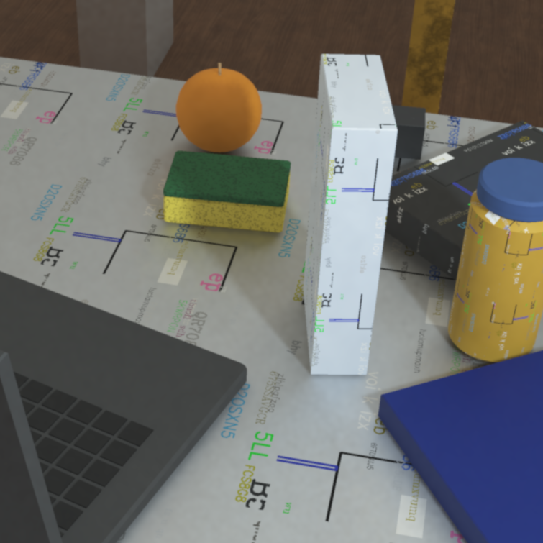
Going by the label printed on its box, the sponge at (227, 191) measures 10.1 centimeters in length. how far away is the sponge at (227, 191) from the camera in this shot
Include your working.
Physical span = 10.1 cm (as stated)
Edge pixels: (165, 185), (287, 197)
Span in pixels = √((287 - 165)² + (197 - 185)²) = 123 px
Focal length ≈ 1160 px
Depth = focal length · physical span / span in pixels = 1160 · 10.1 / 123 = 95.3 cm
